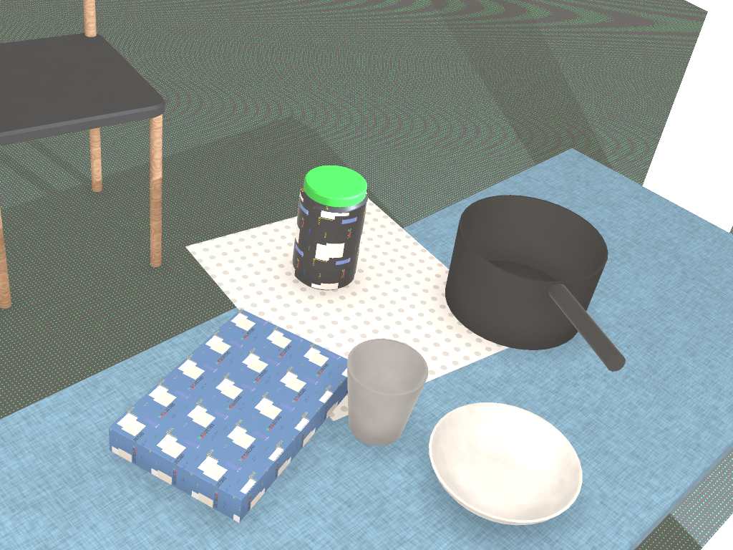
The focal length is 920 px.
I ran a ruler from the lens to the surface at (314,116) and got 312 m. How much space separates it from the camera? That 312 m doesn't fit this picture. I'd estimate 312 cm.
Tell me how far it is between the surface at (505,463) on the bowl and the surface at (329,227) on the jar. 37 cm
